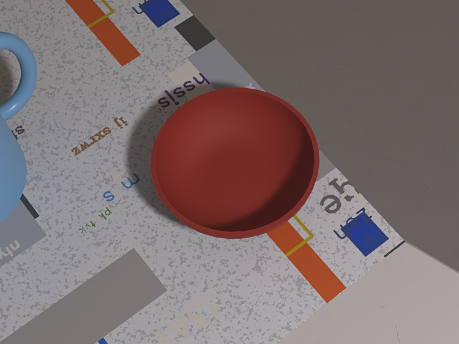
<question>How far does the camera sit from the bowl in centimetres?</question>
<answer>53.7 centimetres</answer>
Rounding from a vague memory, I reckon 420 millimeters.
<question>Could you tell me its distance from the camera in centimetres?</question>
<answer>53.7 centimetres</answer>
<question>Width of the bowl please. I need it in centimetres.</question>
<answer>10.2 centimetres</answer>
